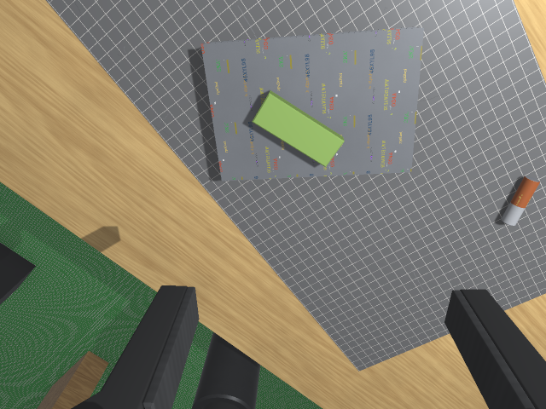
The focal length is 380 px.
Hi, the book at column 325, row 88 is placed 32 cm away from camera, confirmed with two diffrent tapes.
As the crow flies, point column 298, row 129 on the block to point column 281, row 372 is 35 cm.
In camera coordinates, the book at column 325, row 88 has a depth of 32 cm.
